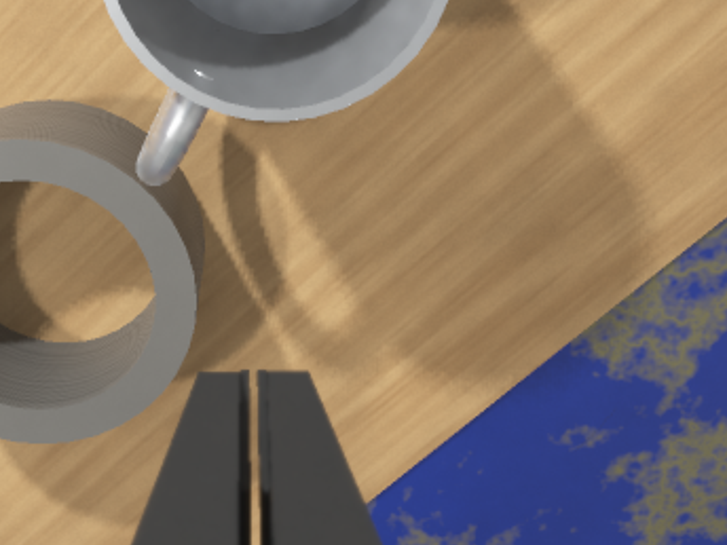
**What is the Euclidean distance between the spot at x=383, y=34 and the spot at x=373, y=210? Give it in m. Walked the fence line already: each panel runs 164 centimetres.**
About 0.102 meters apart.

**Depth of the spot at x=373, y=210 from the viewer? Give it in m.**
Close to 0.385 meters.

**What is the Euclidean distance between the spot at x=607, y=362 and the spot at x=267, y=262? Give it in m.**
They're about 0.128 meters apart.

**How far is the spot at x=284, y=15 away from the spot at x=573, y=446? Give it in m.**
About 0.192 meters apart.

